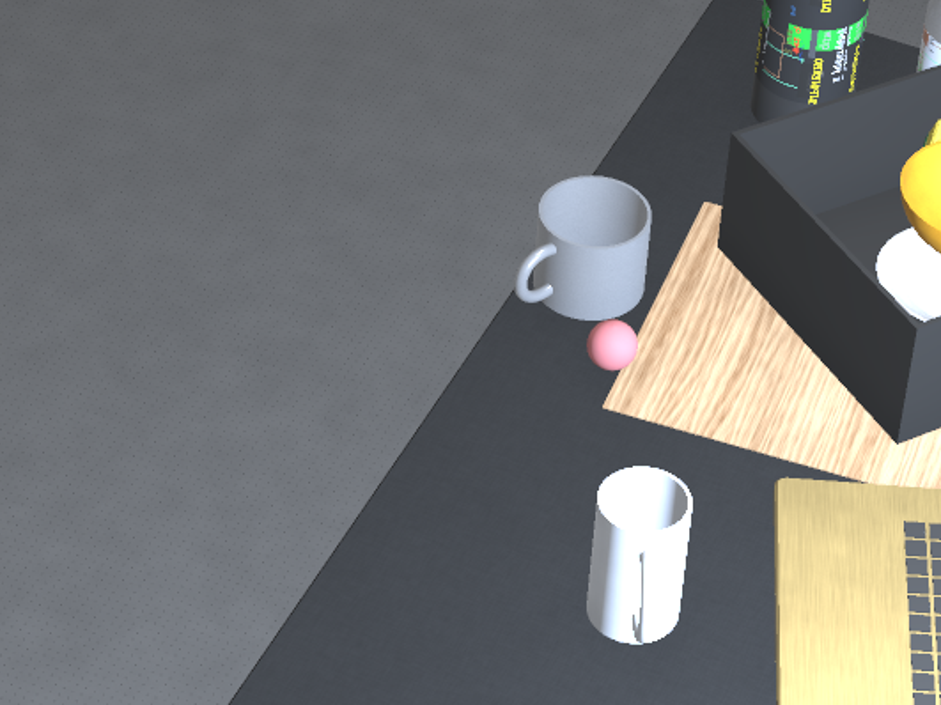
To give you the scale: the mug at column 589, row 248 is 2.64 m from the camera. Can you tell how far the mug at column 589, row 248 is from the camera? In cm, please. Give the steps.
Distance from the camera = 264.0 cm, as given
So the depth is 264.0 cm.
